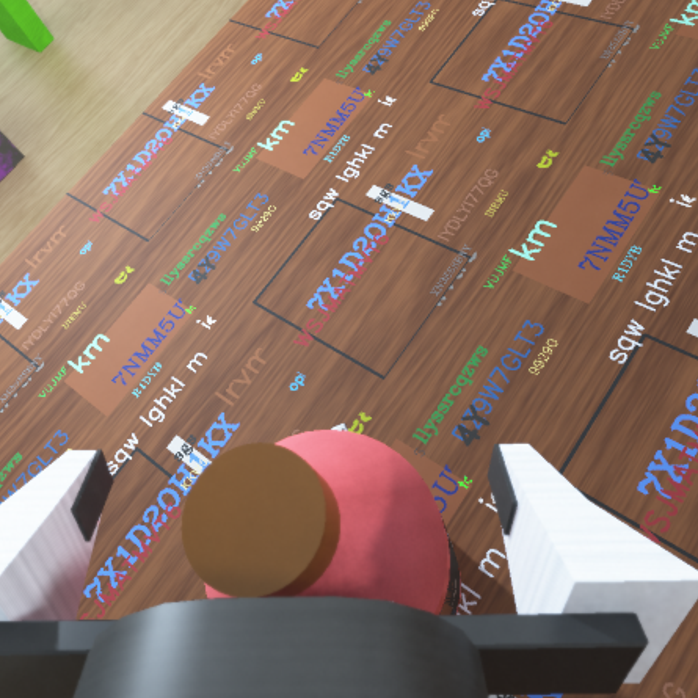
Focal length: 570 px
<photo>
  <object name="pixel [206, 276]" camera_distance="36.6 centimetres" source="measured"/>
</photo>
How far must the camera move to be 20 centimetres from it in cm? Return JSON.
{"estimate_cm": 16.6}
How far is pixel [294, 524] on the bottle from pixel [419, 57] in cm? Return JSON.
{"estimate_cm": 39.1}
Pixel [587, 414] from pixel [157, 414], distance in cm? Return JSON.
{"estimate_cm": 23.3}
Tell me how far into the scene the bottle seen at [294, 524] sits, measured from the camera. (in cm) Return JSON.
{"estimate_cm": 10.8}
